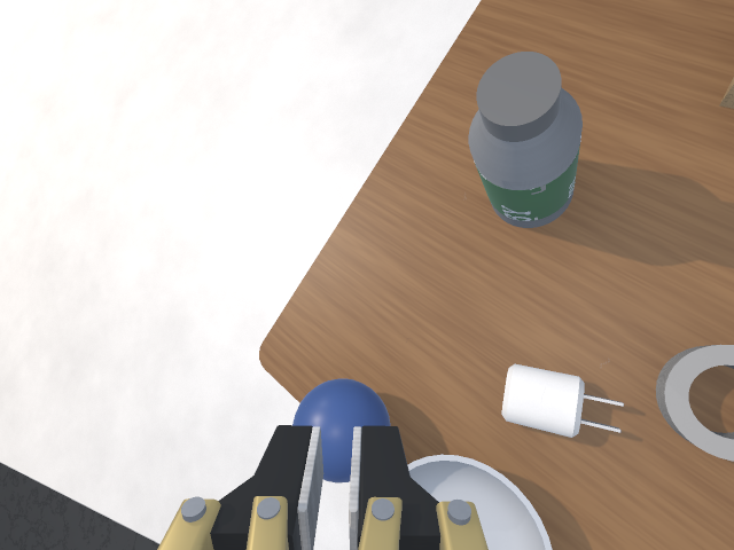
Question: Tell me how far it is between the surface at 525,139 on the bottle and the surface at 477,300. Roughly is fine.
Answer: 11 centimetres

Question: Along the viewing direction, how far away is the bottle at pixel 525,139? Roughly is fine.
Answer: 17 centimetres

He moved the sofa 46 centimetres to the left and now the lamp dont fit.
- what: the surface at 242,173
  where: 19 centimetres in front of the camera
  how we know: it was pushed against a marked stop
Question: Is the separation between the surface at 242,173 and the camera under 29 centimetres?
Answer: Yes

